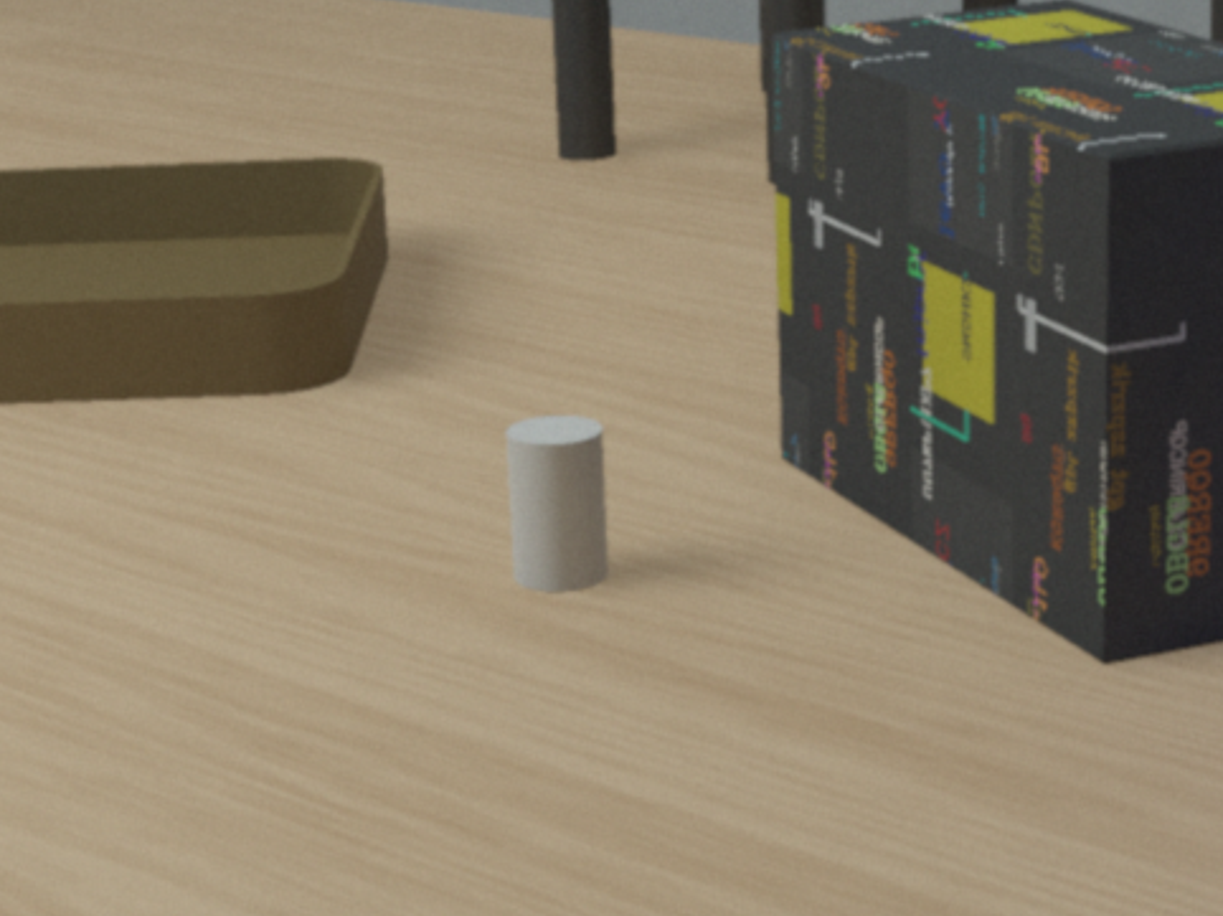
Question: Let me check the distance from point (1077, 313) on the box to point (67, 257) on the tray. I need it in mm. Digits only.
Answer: 363

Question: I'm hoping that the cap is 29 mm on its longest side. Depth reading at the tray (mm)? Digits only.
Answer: 819

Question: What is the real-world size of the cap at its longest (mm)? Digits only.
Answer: 31

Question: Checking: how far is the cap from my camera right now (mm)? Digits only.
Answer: 572

